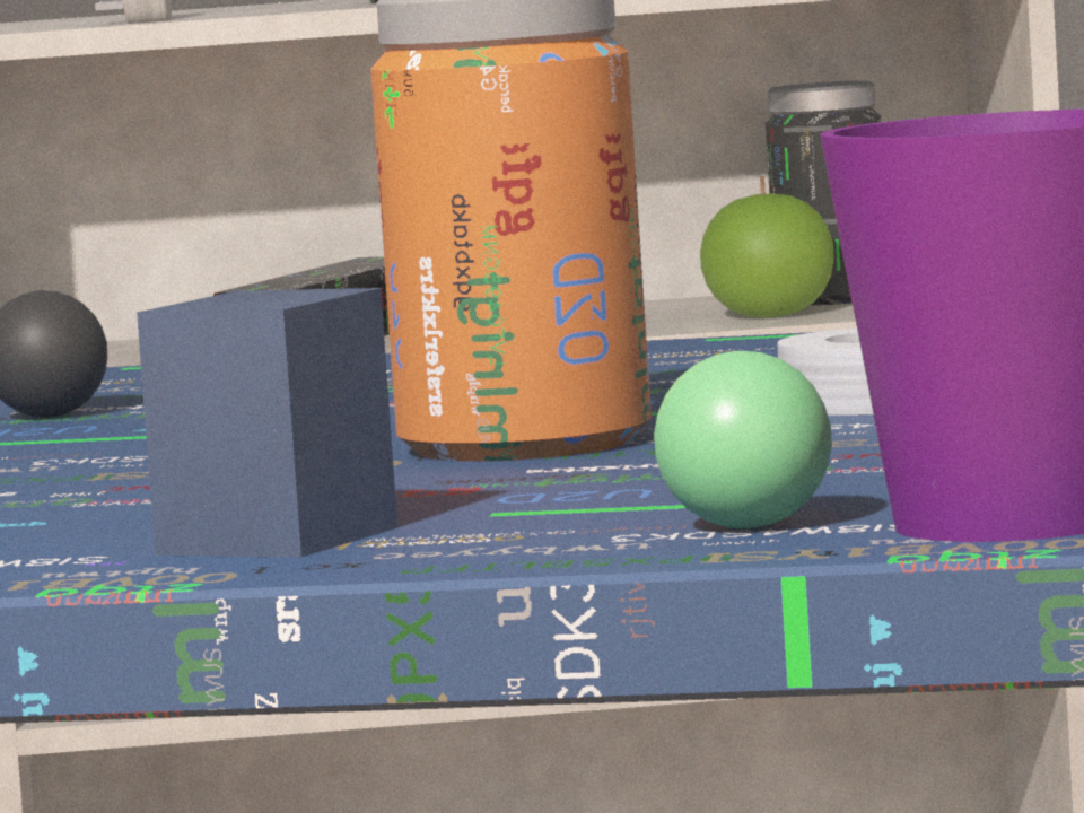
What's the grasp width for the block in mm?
62 mm

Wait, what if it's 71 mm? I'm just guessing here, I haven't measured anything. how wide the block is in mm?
It's about 62 mm across.

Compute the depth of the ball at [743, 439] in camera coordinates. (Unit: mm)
Approximately 1166 mm.

